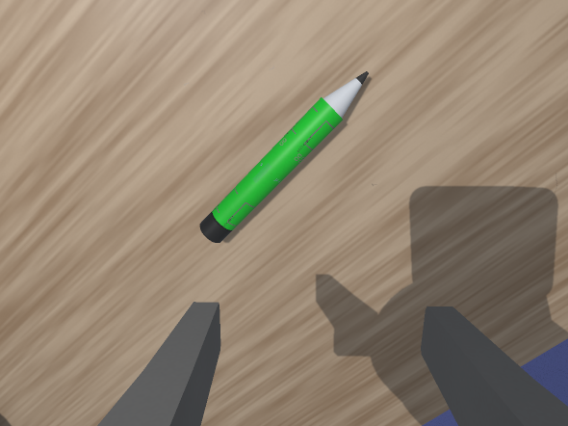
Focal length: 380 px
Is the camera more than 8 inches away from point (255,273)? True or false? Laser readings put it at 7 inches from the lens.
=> False.
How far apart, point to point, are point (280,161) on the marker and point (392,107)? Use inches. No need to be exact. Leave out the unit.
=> 2
